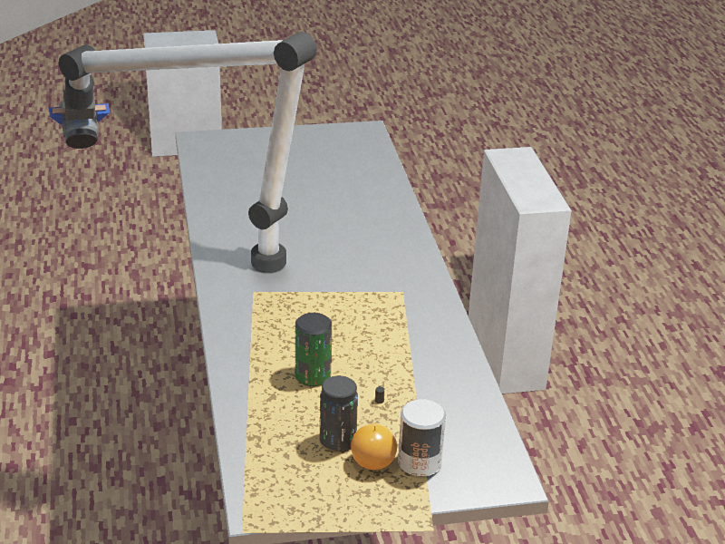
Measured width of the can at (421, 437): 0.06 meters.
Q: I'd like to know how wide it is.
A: The width across the can at (421, 437) works out to 0.06 meters.
